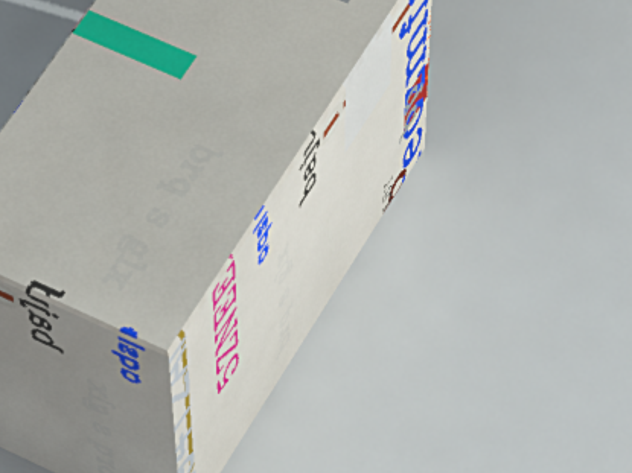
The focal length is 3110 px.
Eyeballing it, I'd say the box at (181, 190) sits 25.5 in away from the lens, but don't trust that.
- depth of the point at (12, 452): 27.9 in
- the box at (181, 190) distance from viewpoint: 25.9 in
